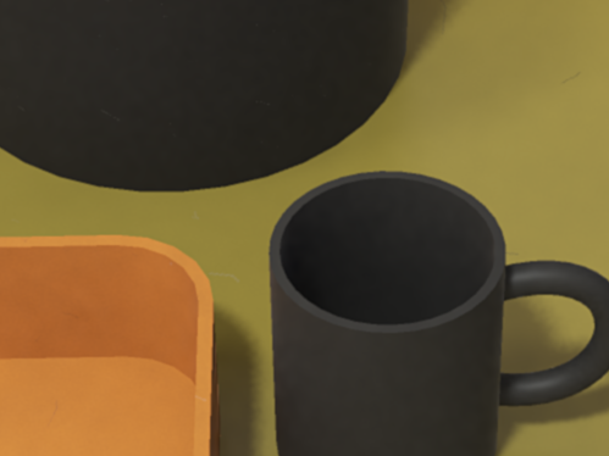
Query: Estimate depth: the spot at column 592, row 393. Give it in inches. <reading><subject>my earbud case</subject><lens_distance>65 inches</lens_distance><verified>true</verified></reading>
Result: 30.9 inches
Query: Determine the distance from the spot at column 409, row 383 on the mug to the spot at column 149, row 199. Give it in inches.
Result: 6.8 inches
